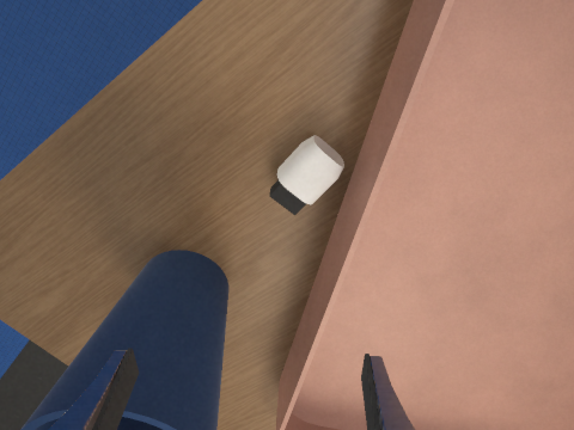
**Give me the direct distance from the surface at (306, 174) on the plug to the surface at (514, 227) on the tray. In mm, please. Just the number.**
108

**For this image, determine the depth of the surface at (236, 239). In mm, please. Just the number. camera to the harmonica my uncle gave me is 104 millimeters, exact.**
217

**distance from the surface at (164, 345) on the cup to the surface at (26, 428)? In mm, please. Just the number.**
46

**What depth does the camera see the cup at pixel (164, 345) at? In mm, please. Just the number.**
161

